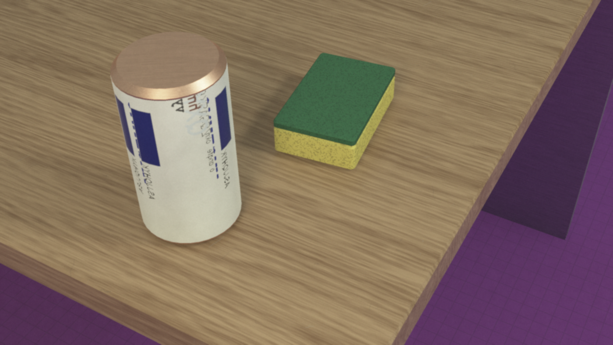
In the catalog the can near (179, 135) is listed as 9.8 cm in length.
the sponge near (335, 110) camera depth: 41.4 cm.
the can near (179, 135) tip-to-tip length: 9.8 cm.
